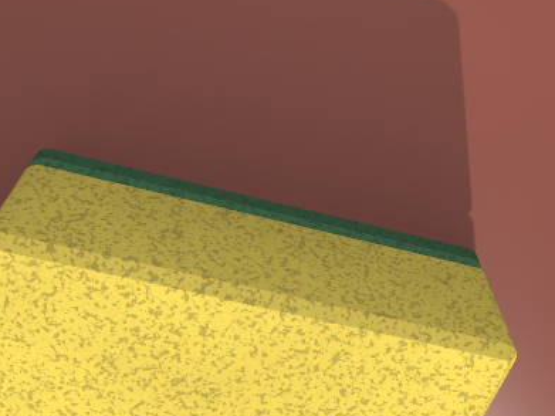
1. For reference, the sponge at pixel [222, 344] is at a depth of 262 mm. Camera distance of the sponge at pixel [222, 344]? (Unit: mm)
262 mm.
